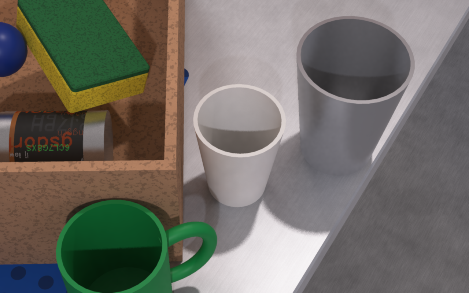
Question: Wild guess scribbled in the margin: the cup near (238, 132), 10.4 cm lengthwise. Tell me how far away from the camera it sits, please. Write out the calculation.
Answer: True span: about 9.3 cm
Endpoints: (214, 197), (251, 85)
Span in the image = sqrt((251 - 214)^2 + (197 - 85)^2) = 118 px
Focal length: about 760 px
Depth = focal length * true span / span in the image = 760 * 9.3 / 118 = 59.9 cm
